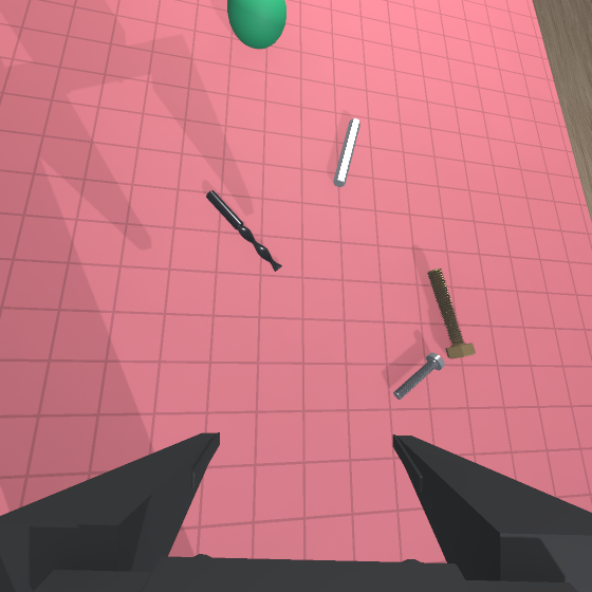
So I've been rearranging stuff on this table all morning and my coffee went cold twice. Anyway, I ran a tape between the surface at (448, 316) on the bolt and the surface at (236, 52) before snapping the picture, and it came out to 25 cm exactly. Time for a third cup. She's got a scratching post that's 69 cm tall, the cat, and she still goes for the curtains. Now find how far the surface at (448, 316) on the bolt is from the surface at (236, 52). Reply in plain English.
It comes to 25 cm.
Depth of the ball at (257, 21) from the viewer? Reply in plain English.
22 cm from the camera.
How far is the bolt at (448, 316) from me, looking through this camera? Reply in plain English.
21 cm.
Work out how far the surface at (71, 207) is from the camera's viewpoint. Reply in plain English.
The depth is 19 cm.
